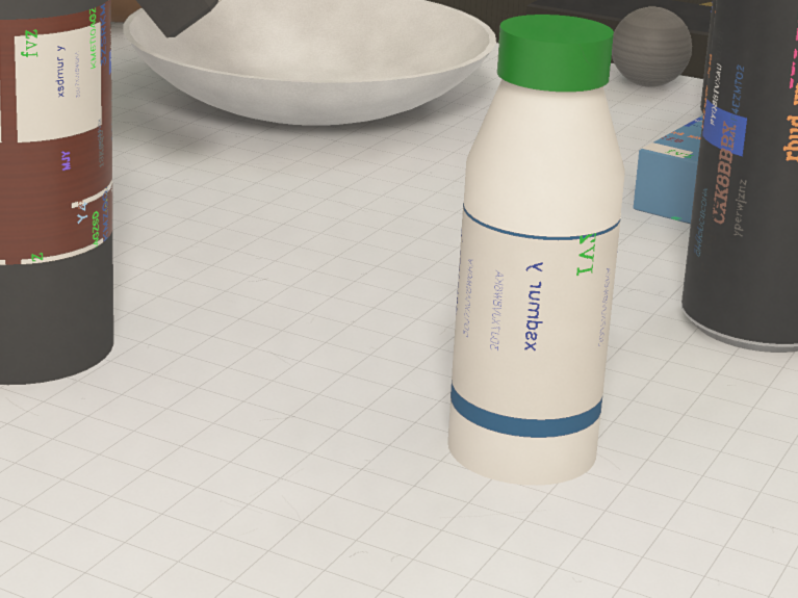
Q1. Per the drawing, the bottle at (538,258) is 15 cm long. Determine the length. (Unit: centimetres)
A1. 15 cm

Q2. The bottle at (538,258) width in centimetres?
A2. 4.8 cm

